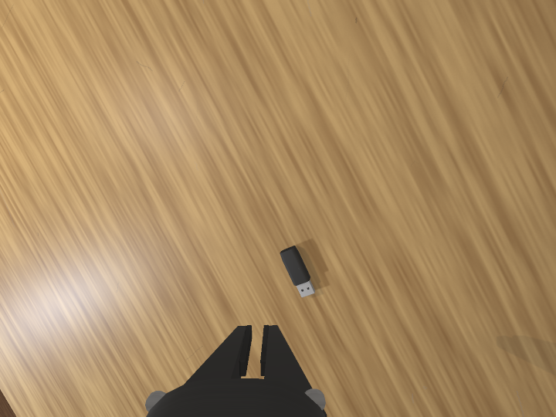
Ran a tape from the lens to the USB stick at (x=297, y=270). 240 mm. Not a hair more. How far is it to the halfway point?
That would be 120 mm.

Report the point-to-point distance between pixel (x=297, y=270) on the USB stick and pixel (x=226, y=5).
It comes to 215 mm.

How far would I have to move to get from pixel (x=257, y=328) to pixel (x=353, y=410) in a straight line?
I get 110 mm.

